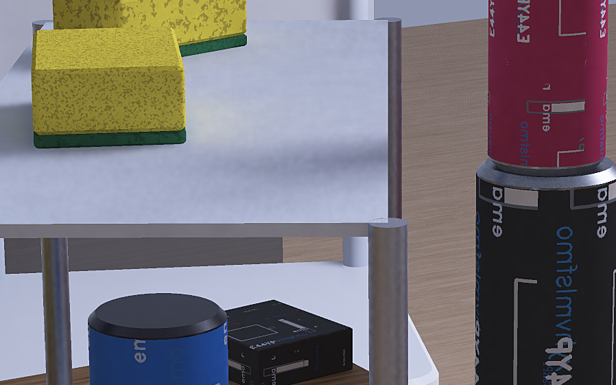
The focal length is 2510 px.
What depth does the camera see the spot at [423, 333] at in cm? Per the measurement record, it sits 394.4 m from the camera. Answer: That 394.4 m doesn't fit this picture. I'd estimate 394.4 centimetres.
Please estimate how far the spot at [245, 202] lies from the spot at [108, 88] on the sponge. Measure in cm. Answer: around 12.5 centimetres
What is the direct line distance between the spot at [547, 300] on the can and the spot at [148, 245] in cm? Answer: around 201.2 centimetres
